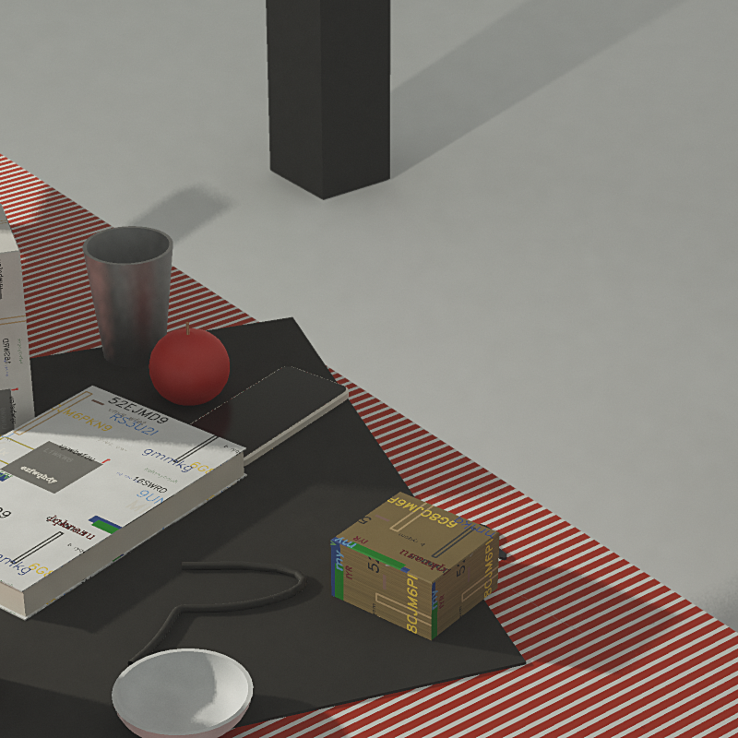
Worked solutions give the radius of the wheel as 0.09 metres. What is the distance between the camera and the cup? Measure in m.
1.71 metres
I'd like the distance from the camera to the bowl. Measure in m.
1.36 metres
